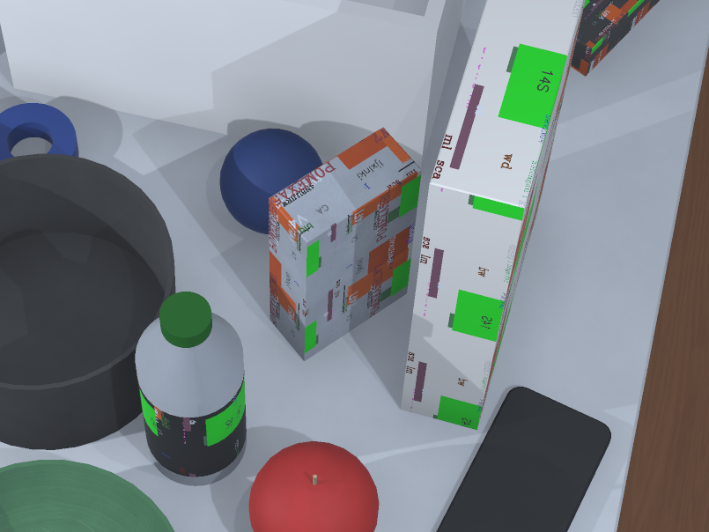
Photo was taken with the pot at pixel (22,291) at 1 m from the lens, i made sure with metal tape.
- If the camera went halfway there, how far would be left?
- Going by the figure you gave, it's 0.5 m.
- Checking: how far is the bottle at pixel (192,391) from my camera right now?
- The camera is 0.867 m from the bottle at pixel (192,391).
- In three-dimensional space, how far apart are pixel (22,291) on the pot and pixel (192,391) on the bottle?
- It comes to 0.172 m.
